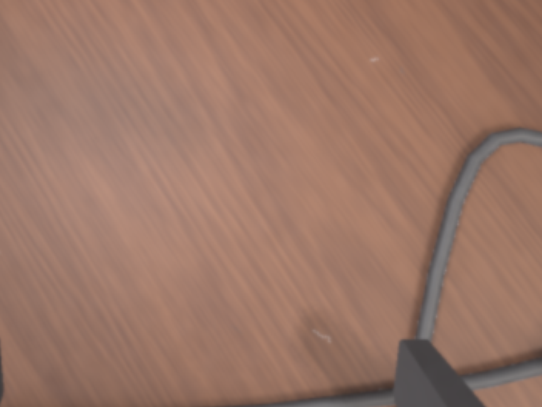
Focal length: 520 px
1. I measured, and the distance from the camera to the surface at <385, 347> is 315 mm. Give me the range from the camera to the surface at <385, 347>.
315 mm
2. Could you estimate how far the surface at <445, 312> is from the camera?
313 mm
